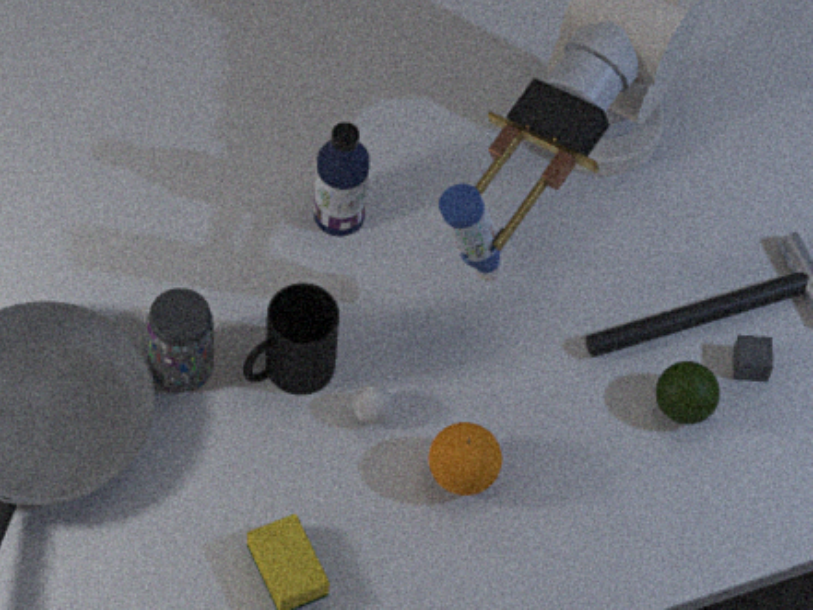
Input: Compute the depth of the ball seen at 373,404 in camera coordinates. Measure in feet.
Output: Close to 8.1 feet.
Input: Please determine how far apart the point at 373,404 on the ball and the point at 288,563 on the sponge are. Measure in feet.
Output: Estimated: 0.6 feet.
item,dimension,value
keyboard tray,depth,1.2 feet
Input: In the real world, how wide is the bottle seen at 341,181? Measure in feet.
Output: Maybe 0.2 feet.
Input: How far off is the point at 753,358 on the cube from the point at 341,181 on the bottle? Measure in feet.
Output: The distance is about 1.6 feet.
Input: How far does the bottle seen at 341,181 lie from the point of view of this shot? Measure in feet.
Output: 8.3 feet.
